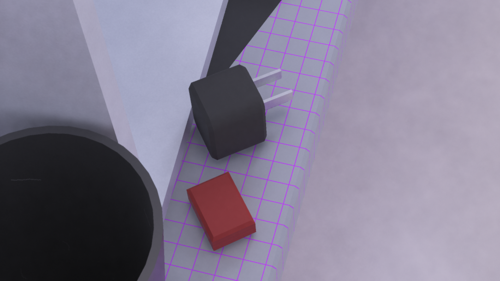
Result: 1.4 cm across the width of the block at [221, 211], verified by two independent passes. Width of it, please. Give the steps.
Real span = 1.4 cm (given)
There's nothing to calculate: the width is 1.4 cm.
